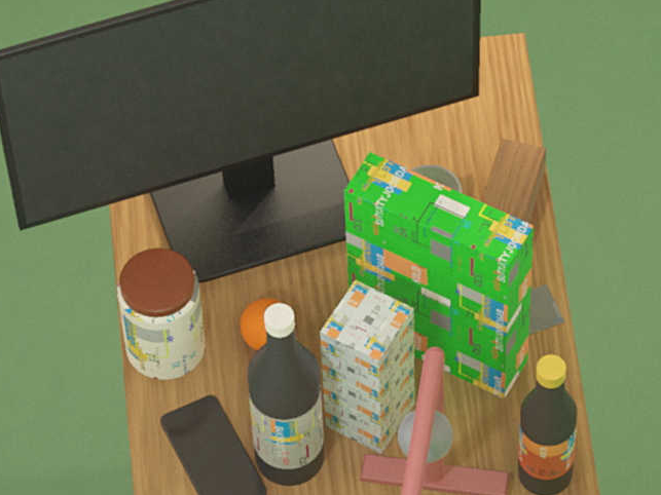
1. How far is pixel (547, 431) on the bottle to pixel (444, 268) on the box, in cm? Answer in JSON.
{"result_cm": 20}
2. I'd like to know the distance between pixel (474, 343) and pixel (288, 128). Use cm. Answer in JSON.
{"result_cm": 33}
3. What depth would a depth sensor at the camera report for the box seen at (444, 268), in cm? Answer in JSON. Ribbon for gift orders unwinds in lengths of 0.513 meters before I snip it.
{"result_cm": 367}
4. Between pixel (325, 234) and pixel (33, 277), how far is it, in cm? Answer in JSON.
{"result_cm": 89}
